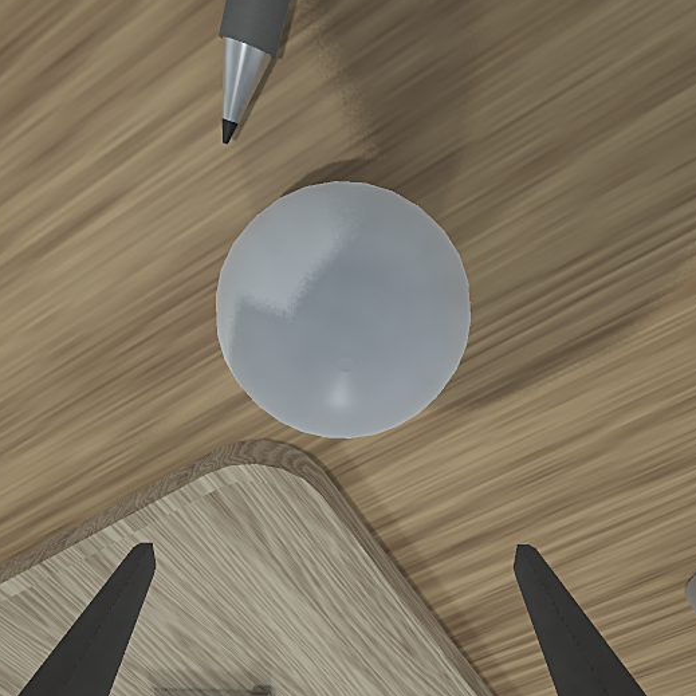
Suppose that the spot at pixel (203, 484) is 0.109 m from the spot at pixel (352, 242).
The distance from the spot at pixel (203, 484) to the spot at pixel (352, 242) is 0.109 m.
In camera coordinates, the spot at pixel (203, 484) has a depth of 0.164 m.
